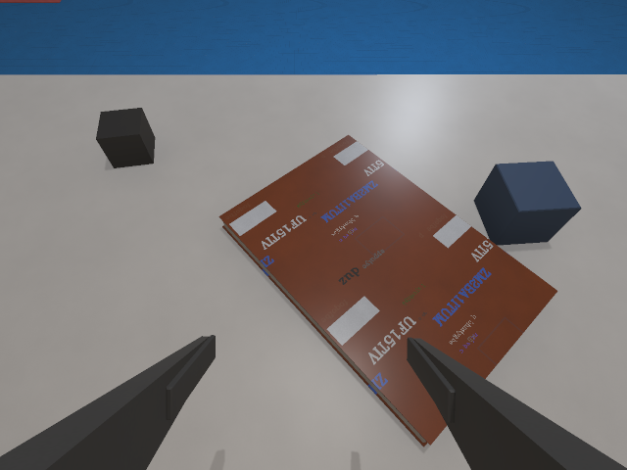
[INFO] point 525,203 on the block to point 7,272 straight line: 41.8 cm
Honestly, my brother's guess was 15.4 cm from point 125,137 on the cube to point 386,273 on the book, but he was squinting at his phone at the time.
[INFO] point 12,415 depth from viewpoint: 24.8 cm
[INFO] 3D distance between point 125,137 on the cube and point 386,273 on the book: 26.2 cm
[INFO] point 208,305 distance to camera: 29.3 cm
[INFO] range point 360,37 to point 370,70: 32.1 cm
